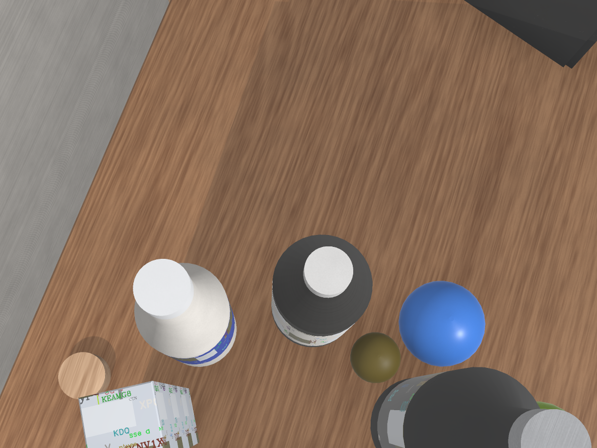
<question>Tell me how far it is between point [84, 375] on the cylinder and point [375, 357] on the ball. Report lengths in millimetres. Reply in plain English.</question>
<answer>Straight-line distance, point [84, 375] on the cylinder to point [375, 357] on the ball: 225 mm.</answer>
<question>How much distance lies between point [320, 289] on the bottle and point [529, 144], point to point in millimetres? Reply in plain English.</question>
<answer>As the crow flies, point [320, 289] on the bottle to point [529, 144] is 304 mm.</answer>
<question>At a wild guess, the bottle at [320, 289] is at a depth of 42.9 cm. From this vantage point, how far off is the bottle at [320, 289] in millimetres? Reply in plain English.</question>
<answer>Seen from the camera, the bottle at [320, 289] lies at a depth of 460 mm.</answer>
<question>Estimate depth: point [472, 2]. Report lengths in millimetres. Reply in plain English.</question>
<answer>The distance from the camera to point [472, 2] is 695 mm.</answer>
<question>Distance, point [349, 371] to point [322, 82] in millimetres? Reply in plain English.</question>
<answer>The vector from point [349, 371] to point [322, 82] has a length of 253 mm.</answer>
